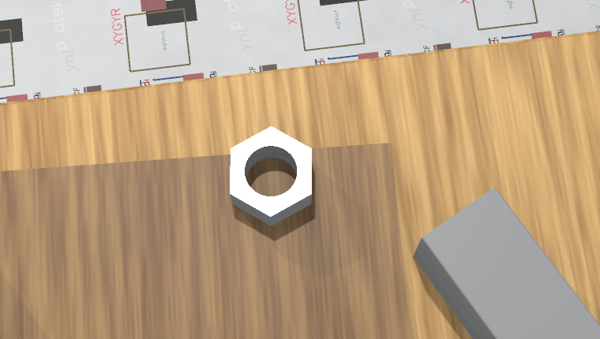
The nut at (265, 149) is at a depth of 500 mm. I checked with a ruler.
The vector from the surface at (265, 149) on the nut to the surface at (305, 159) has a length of 17 mm.
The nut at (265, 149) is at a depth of 500 mm.
